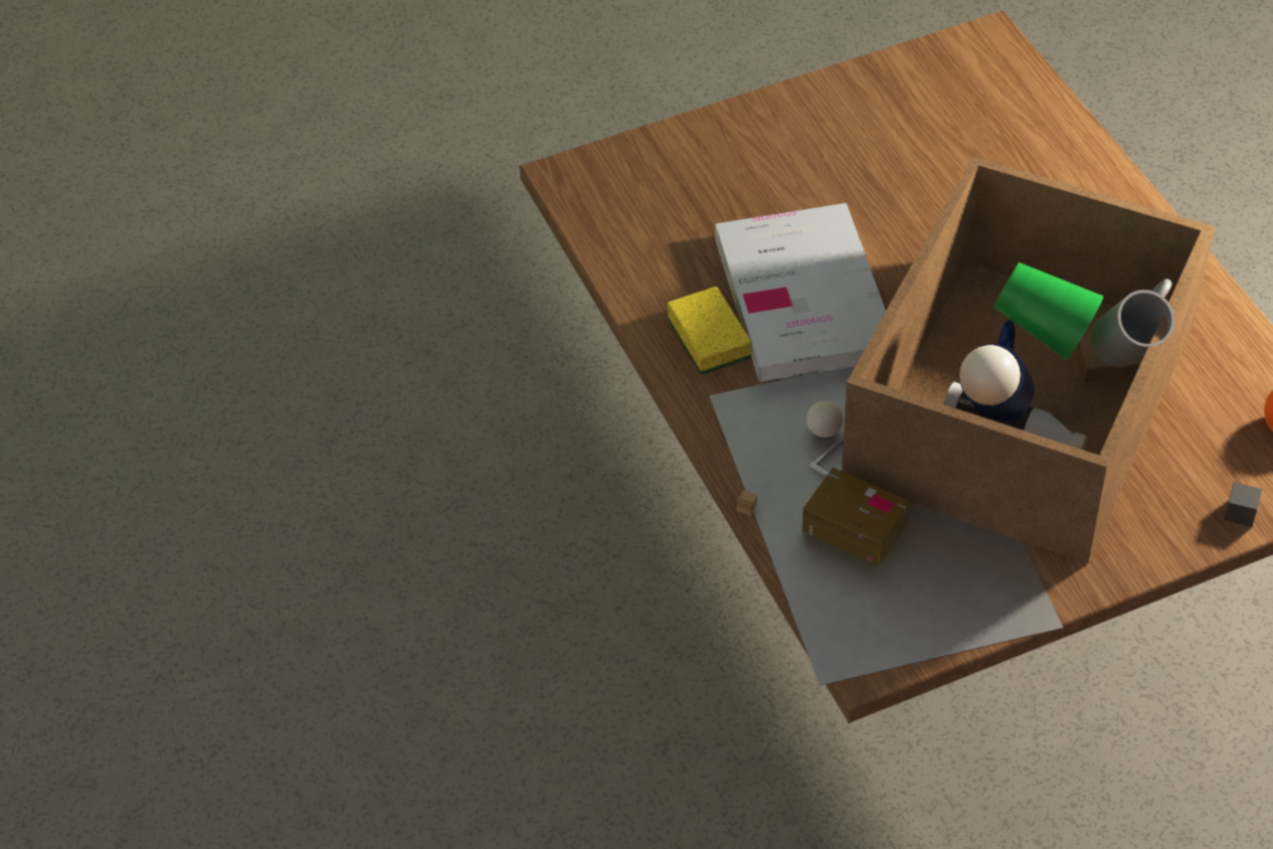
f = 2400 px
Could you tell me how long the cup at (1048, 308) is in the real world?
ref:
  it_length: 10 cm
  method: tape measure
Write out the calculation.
True size: about 10.0 cm (as stated)
Answer: 10.0 cm
